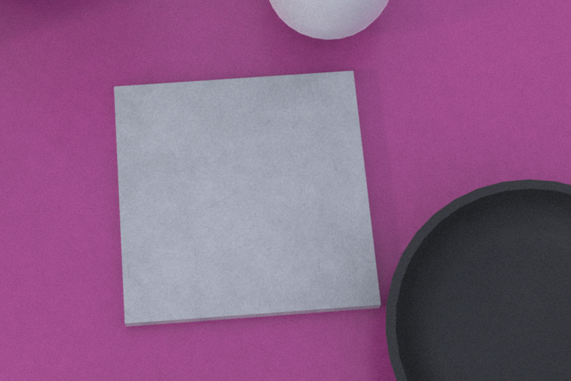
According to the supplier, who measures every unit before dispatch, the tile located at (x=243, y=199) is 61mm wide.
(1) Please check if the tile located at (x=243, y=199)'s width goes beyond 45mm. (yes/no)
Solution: Yes
